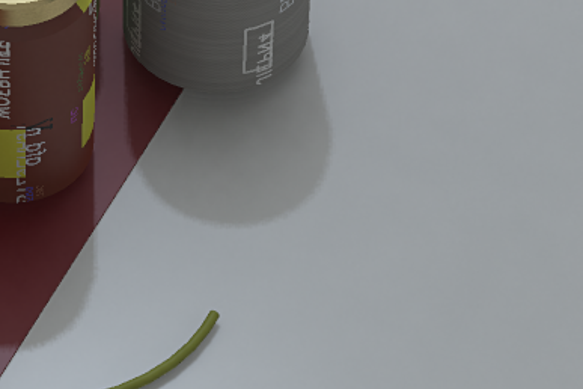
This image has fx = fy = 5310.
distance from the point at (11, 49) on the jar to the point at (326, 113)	20 cm
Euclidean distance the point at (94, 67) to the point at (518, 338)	23 cm
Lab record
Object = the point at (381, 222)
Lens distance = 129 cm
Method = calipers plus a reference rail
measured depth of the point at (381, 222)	129 cm
